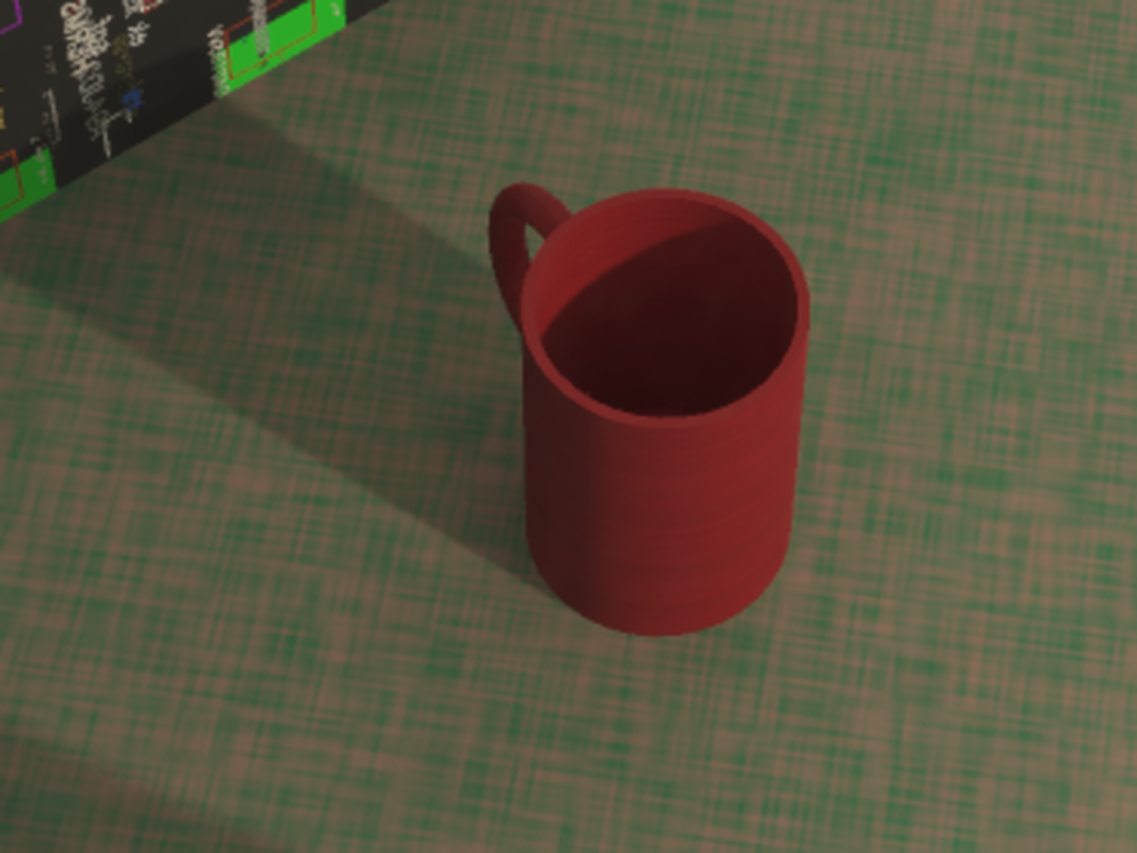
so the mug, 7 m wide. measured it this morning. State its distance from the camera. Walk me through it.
7 m can't be right, so I'll go by the picture.
True span ≈ 6.7 cm
Edge pixels: (524, 409), (799, 409)
Span in the image = 799 - 524 = 275 px
Focal length ≈ 3780 px
Depth = focal length * true span / span in the image = 3780 * 6.7 / 275 = 92.1 cm
